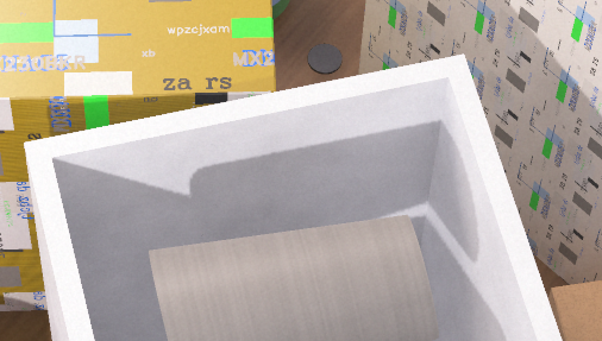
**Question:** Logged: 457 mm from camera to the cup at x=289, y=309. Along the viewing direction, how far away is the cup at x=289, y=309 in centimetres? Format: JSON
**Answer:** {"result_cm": 45.7}

